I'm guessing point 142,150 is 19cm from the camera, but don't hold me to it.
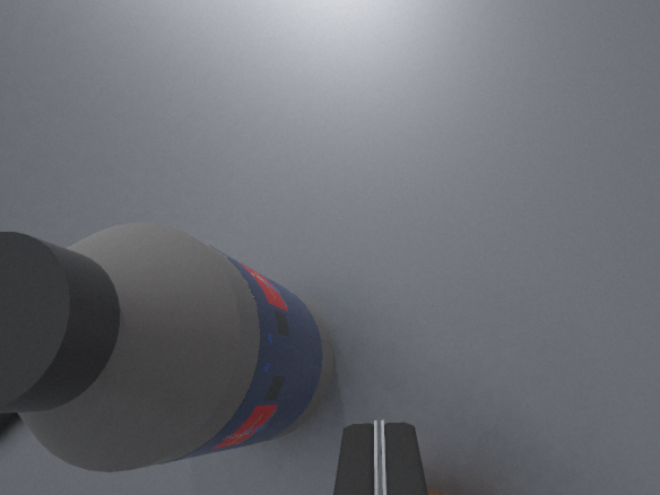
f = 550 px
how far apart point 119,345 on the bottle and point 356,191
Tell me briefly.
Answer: Somewhere around 12.5cm.
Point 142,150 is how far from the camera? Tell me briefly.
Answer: About 24.4cm.
